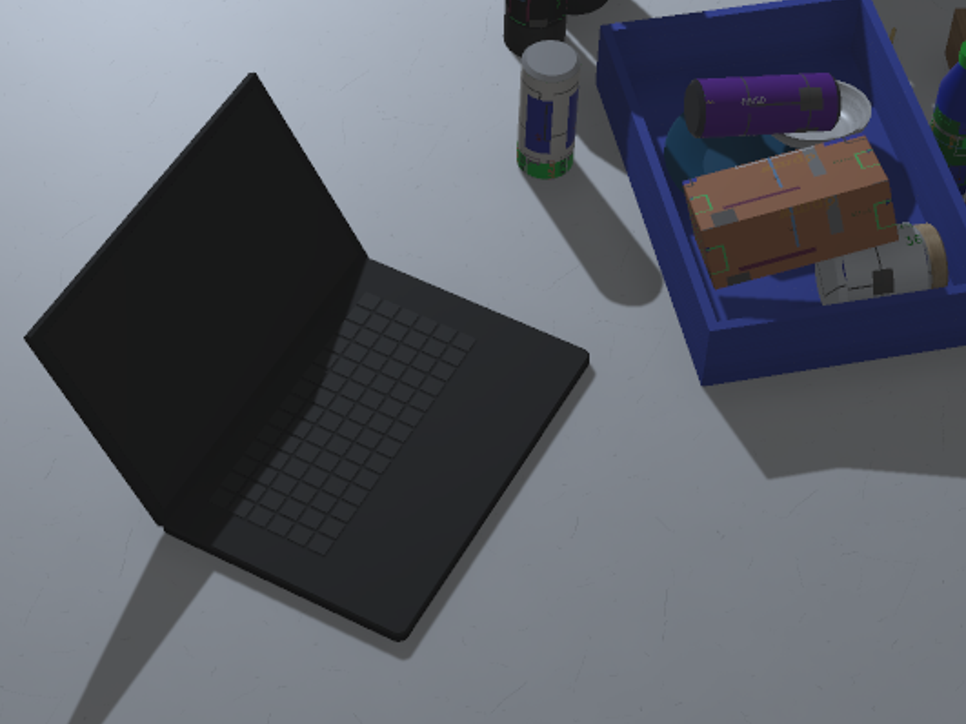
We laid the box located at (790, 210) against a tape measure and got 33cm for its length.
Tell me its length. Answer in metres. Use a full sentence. The overall length of the box located at (790, 210) works out to 0.33 metres.
